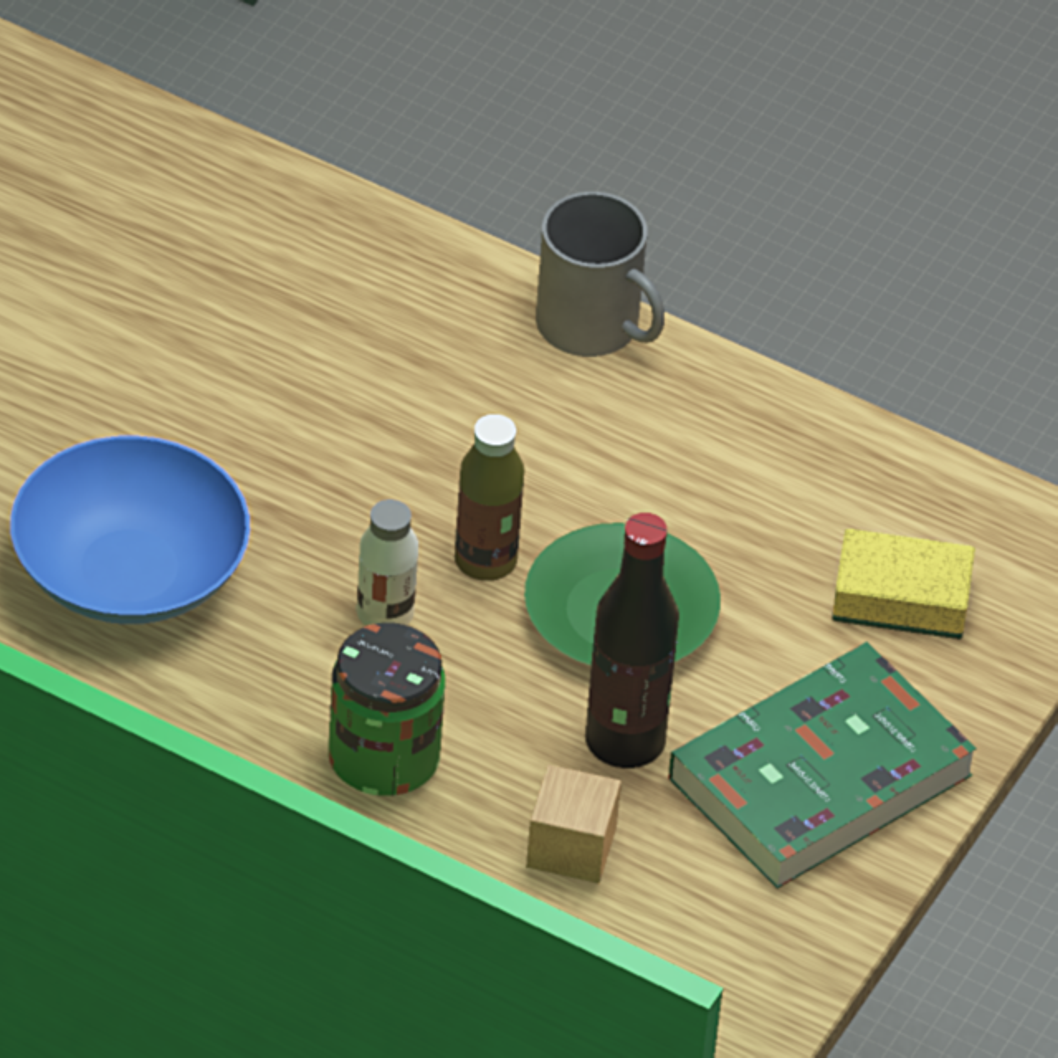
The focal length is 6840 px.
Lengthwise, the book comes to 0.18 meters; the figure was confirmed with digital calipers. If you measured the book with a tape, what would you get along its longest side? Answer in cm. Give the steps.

Real size ≈ 18.0 cm (as stated)
Answer: 18.0 cm
